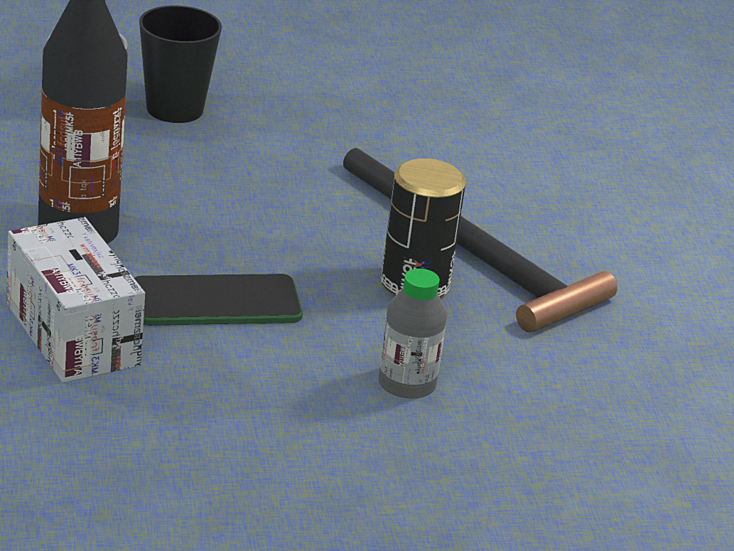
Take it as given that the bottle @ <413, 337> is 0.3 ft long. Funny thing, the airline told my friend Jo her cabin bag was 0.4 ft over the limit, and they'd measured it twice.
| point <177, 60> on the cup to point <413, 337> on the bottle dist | 1.3 ft |
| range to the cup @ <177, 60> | 5.8 ft |
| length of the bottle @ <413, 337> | 0.3 ft |
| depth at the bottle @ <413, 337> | 4.9 ft |
